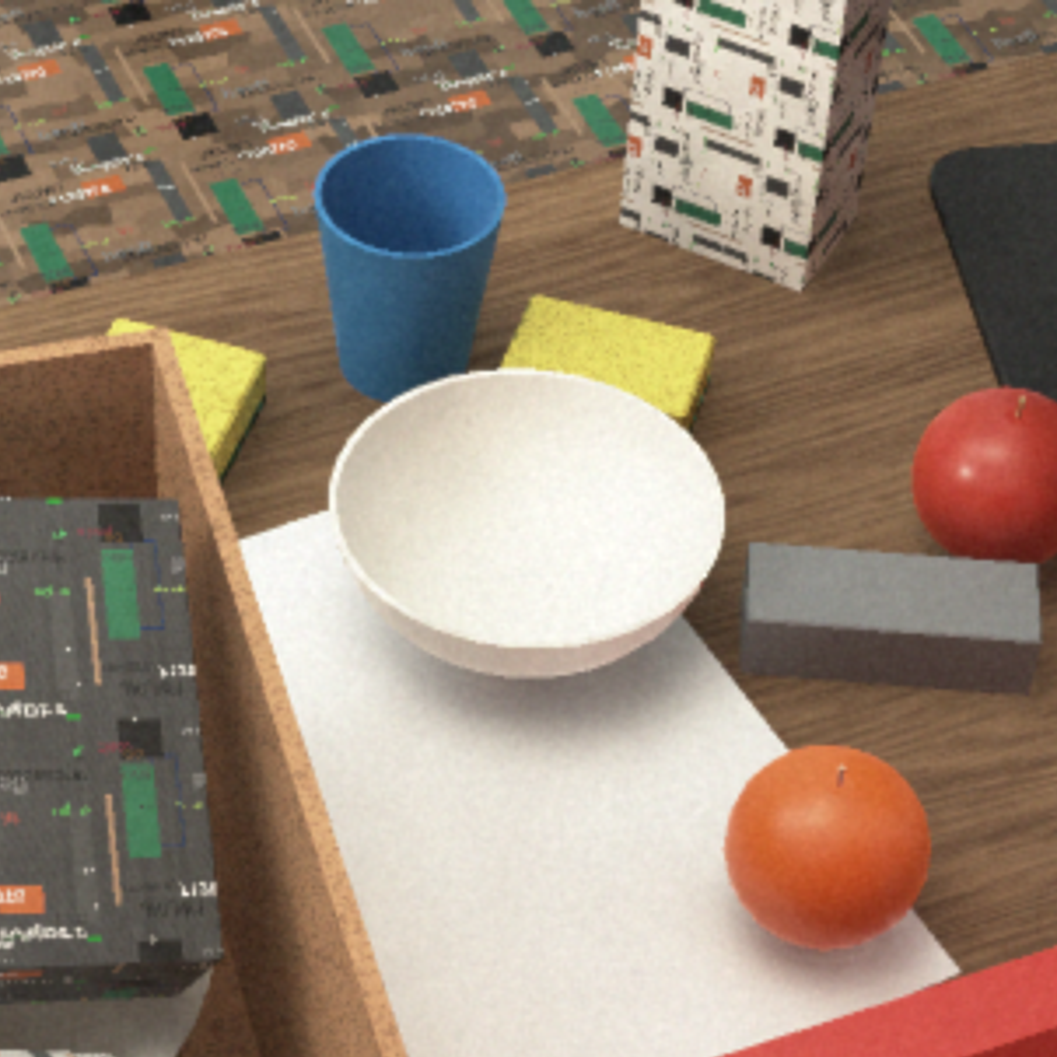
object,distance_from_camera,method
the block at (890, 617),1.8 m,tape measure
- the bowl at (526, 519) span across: 0.2 m
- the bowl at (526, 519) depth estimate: 1.9 m
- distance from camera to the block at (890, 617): 1.8 m
